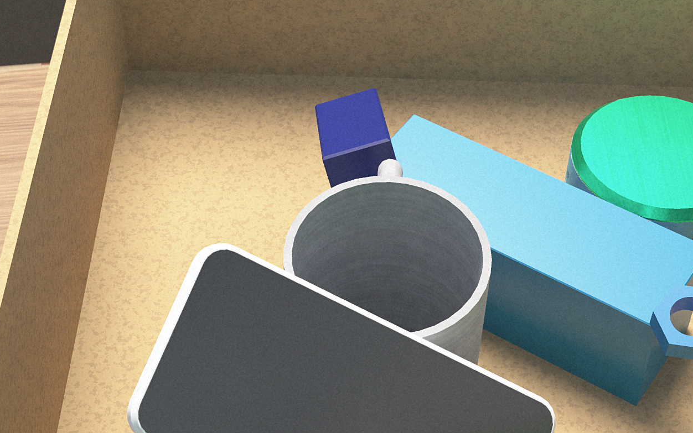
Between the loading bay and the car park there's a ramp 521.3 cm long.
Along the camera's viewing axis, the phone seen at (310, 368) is 47.9 cm out.
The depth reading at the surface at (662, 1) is 73.5 cm.
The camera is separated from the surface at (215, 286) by 46.9 cm.
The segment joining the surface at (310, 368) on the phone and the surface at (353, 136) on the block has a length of 16.4 cm.
